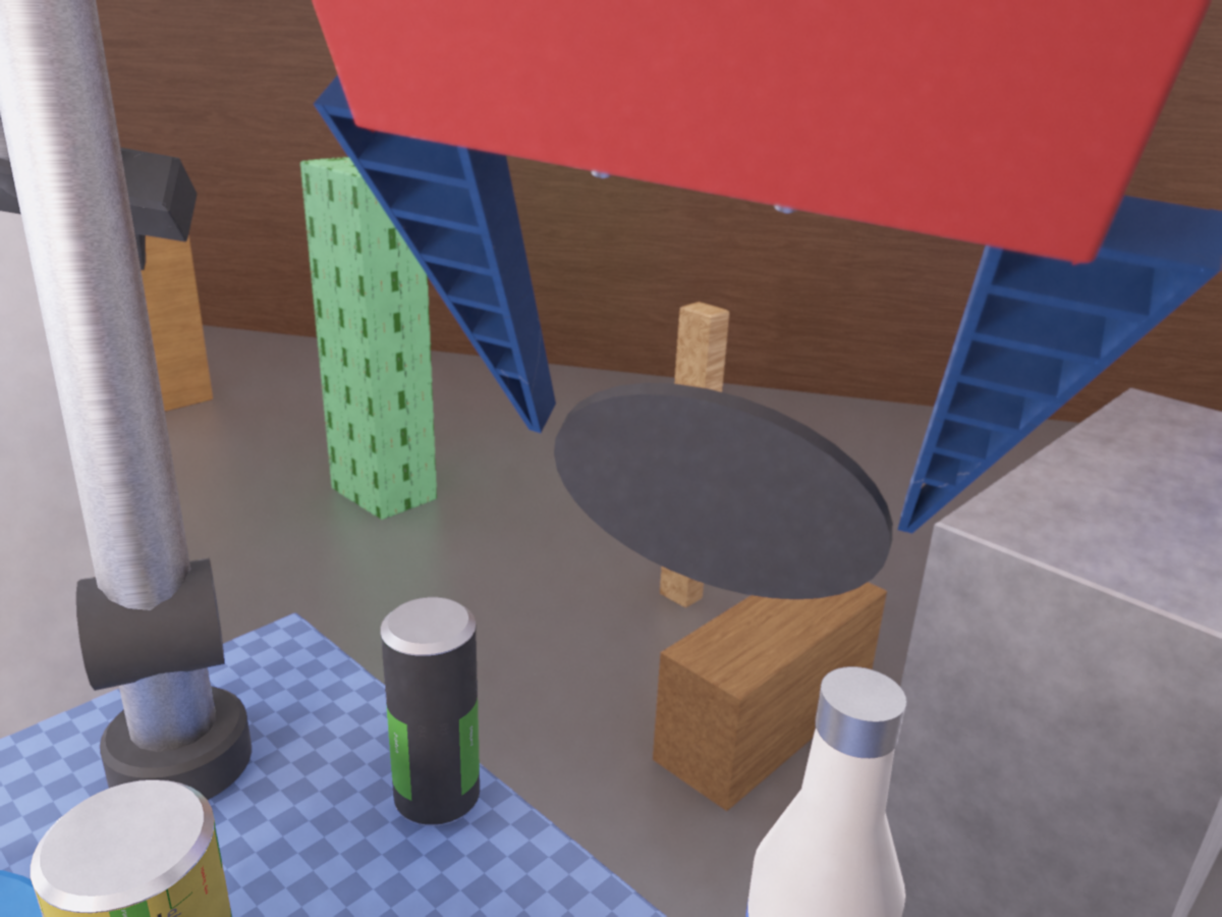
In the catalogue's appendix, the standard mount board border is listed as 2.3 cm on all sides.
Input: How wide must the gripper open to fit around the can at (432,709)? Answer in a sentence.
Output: Edge to edge, the can at (432,709) spans 5.1 cm.
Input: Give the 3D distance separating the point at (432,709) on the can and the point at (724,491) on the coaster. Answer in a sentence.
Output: In the real scene, the point at (432,709) on the can and the point at (724,491) on the coaster are separated by 32.3 cm, point to point.
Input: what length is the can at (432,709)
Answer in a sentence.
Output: The overall length of the can at (432,709) works out to 13.9 cm.
